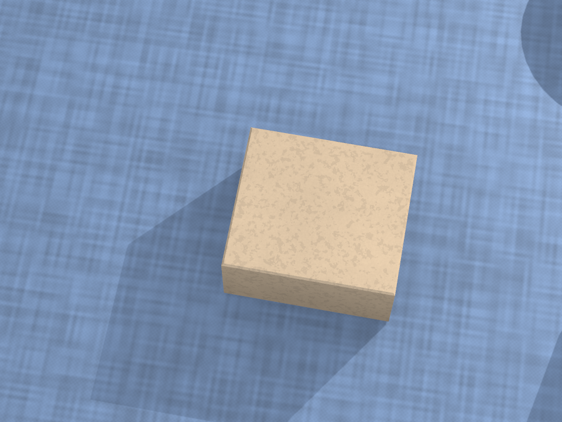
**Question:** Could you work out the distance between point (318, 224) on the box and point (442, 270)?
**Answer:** 6.3 cm

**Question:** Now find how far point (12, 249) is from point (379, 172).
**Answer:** 15.8 cm

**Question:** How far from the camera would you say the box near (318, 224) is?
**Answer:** 55.3 cm

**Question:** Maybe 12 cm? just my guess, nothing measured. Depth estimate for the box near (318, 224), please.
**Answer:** 55.3 cm

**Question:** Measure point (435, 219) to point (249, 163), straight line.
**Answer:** 8.7 cm

